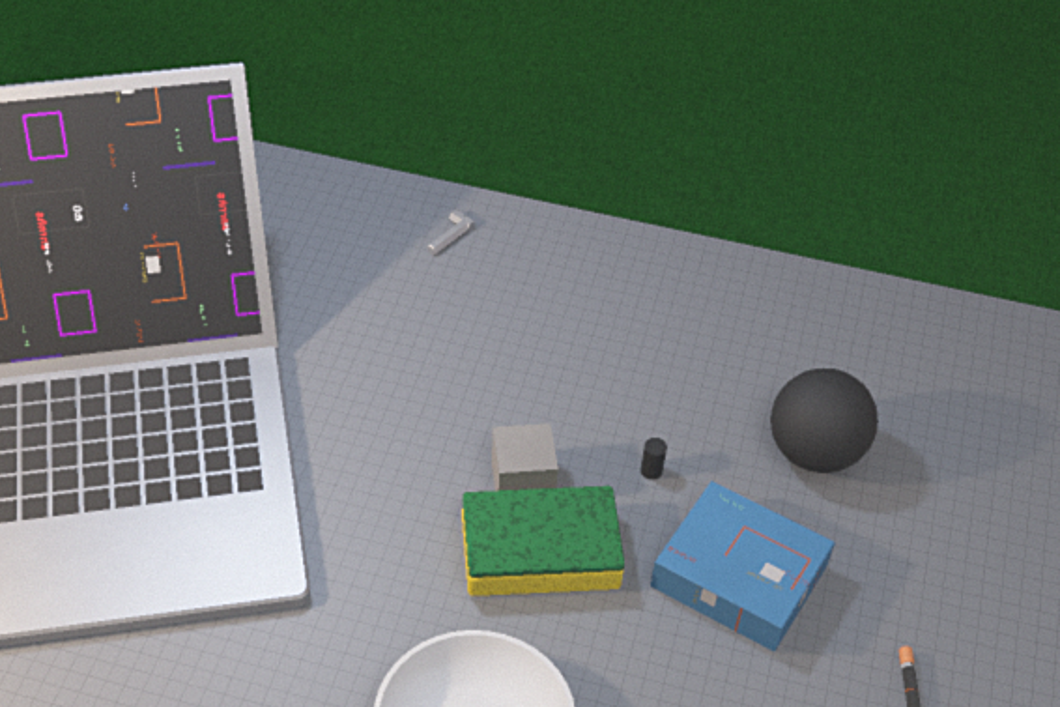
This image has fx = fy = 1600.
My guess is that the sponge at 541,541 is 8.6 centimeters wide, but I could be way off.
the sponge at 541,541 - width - 6.5 centimeters
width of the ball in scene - 6.5 centimeters
